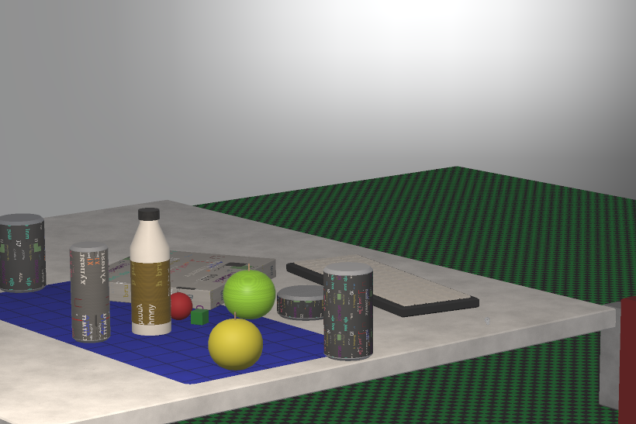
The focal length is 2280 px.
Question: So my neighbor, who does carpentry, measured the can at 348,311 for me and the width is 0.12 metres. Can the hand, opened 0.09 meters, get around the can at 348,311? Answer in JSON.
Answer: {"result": false}

